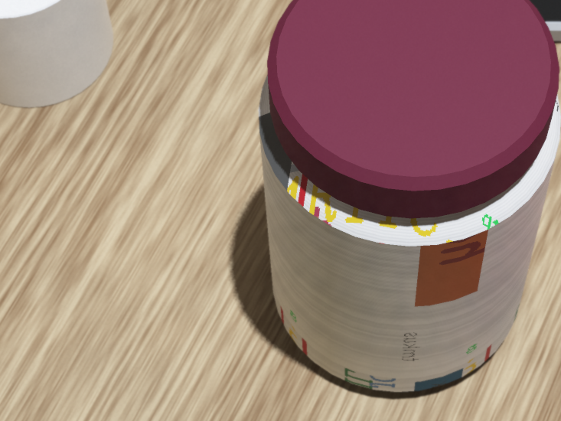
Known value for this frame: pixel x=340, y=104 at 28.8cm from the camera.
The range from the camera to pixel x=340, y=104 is 28.8cm.
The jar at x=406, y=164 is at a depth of 28.1cm.
